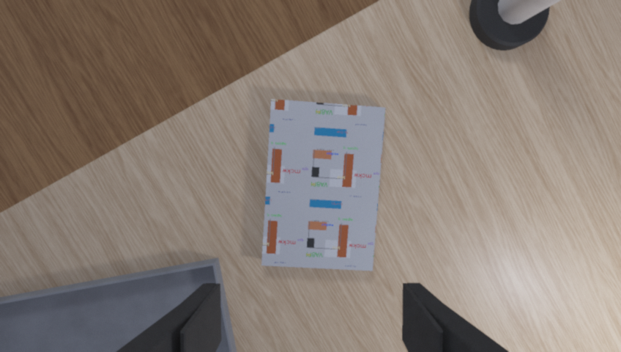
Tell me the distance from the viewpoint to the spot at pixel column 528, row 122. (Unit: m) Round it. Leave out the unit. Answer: 0.42
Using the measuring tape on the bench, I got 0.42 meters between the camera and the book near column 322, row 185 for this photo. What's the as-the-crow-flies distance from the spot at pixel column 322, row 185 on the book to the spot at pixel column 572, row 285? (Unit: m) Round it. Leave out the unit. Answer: 0.38
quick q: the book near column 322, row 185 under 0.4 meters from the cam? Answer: Nope.
